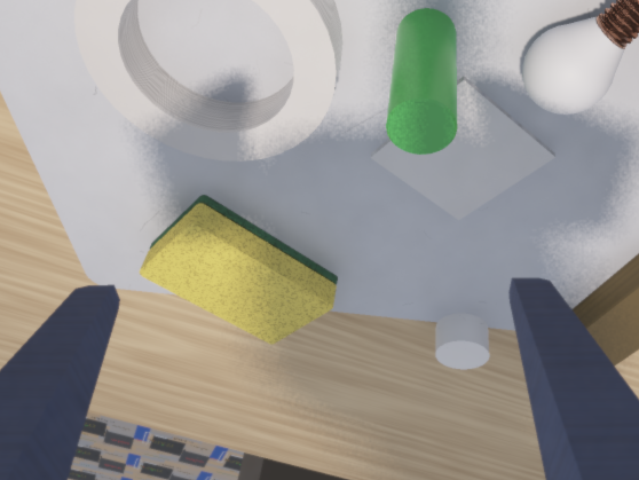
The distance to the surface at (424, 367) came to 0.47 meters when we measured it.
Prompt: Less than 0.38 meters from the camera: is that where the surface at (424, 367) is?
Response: No

